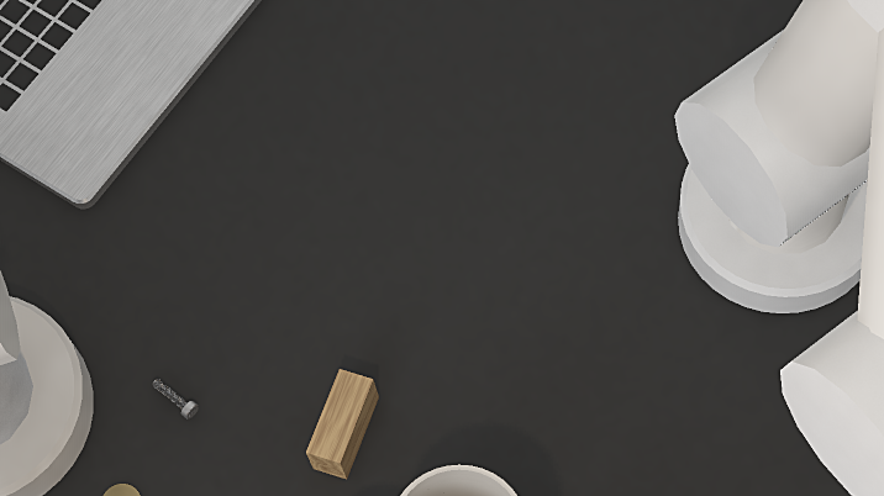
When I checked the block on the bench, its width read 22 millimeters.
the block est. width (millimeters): 22
